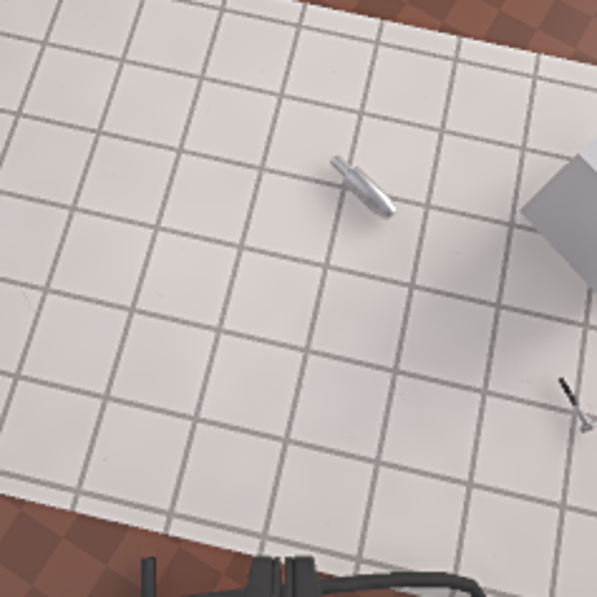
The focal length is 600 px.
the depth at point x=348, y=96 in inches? 11.5 in.
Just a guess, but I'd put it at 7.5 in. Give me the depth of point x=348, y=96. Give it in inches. 11.5 in.
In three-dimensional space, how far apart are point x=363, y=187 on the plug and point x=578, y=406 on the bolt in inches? 5.1 in.
